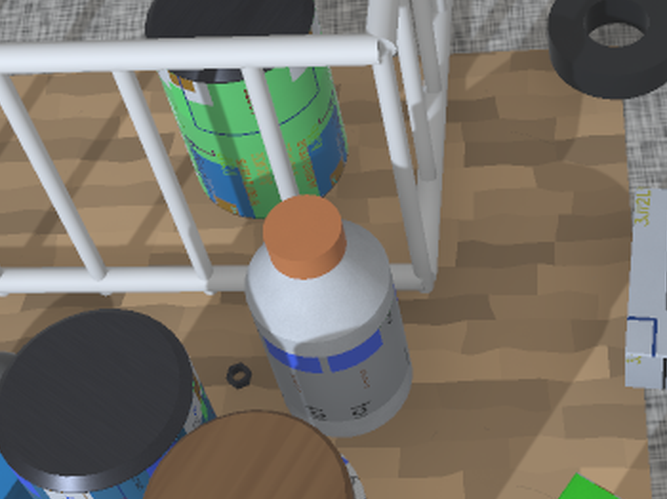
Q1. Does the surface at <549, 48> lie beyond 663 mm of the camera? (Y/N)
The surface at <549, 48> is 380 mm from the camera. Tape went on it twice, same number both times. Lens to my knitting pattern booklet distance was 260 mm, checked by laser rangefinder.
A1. N

